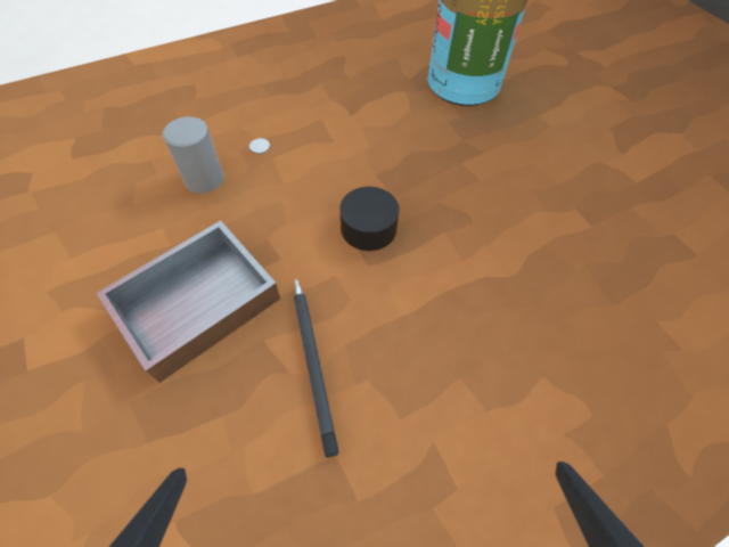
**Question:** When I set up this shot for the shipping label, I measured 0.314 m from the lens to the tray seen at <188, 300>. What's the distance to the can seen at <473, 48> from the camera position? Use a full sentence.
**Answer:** Along the camera's viewing axis, the can seen at <473, 48> is 0.384 m out.

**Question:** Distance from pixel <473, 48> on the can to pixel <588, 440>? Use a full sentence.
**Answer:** The 3D distance between pixel <473, 48> on the can and pixel <588, 440> comes to 0.32 m.

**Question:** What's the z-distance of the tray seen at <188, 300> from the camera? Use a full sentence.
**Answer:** The camera sees the tray seen at <188, 300> at a depth of 0.314 m.

